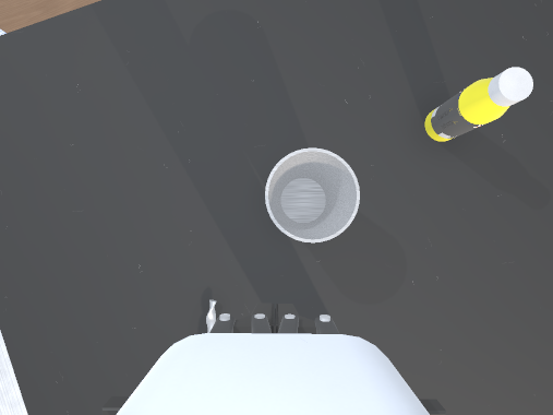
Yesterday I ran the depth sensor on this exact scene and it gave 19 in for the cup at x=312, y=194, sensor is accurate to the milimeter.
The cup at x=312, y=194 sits 19 in from the camera.
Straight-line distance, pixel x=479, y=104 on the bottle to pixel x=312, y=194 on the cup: 10 in.
